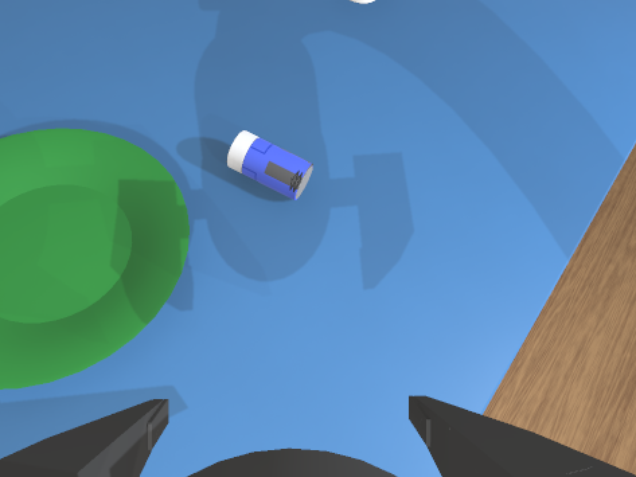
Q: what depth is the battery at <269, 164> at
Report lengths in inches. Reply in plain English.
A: Depth: 9.6 inches.
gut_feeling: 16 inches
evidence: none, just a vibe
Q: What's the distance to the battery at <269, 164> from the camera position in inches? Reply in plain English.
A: It's 9.6 inches away.
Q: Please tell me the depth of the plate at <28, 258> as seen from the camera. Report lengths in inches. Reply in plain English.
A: The plate at <28, 258> sits about 8.2 inches away.
